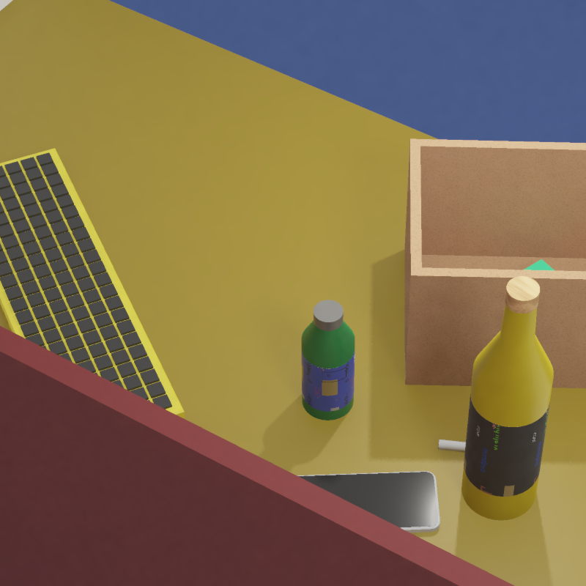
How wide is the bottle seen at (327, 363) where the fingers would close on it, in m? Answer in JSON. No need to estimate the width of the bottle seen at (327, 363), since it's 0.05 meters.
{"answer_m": 0.05}

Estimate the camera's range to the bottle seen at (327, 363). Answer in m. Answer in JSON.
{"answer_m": 1.75}

